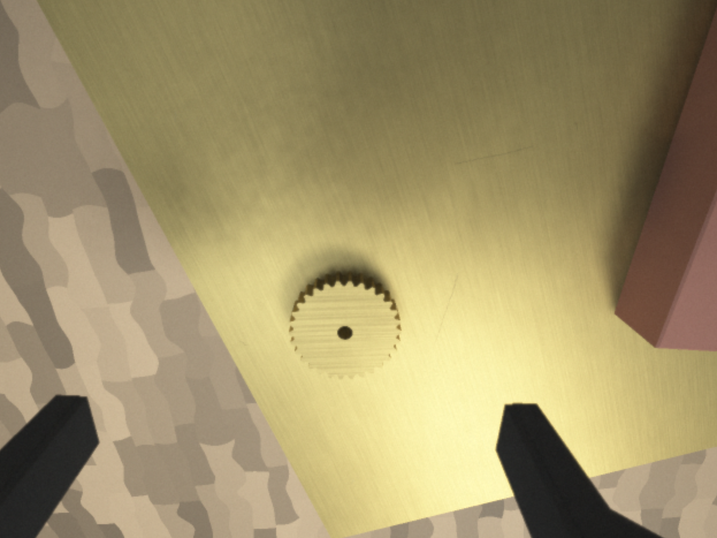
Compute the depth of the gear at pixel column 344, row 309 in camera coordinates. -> approx. 17.7 centimetres
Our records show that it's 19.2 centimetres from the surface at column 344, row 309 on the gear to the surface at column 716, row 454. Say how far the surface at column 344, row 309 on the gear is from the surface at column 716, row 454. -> 19.2 centimetres
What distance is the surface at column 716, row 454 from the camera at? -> approx. 21.1 centimetres
